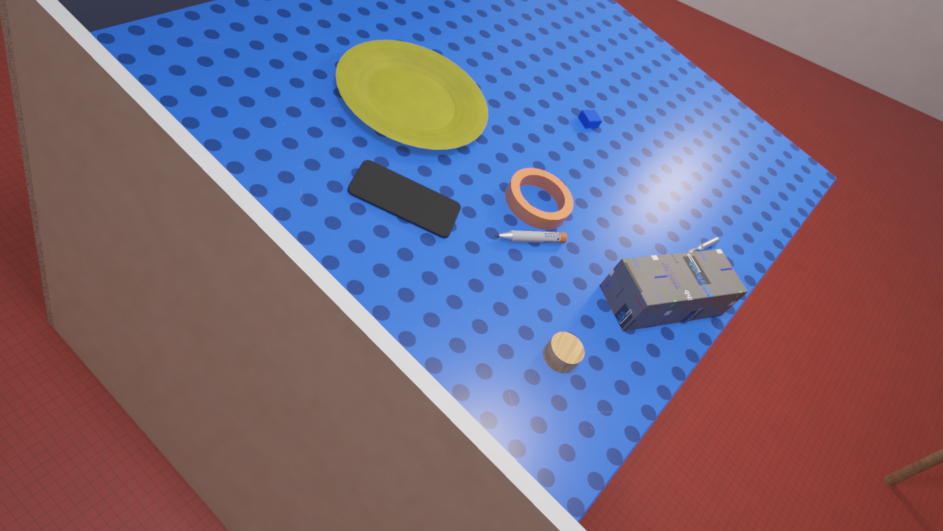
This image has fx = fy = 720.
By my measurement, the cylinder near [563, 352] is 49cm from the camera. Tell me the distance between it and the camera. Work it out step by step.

Depth = 49.0 cm (your figure)
So the depth is 49.0 cm.
